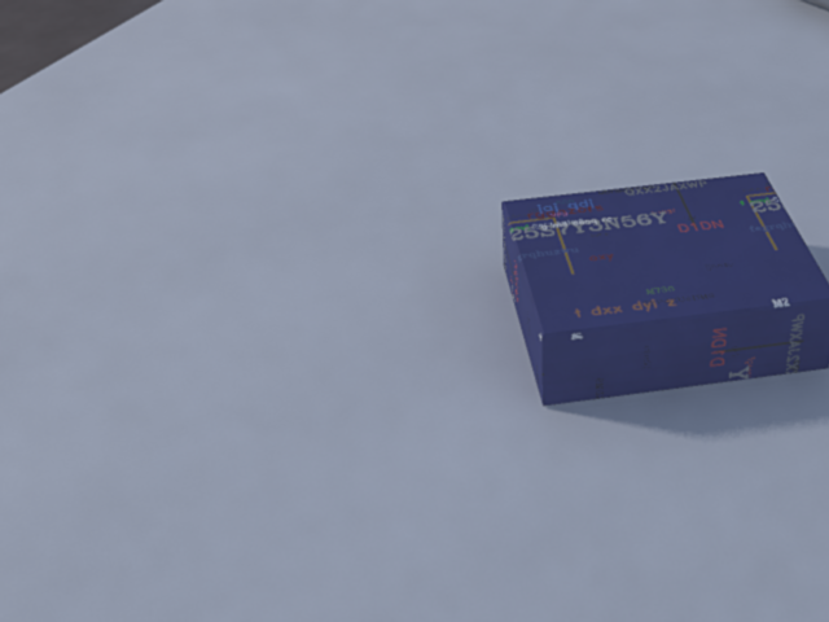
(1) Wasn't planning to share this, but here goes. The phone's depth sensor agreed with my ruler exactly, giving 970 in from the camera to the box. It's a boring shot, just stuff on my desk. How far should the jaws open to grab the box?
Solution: ~3.6 in
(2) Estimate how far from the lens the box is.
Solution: It looks closer to 16 in, so I'd double-check that 970 in.
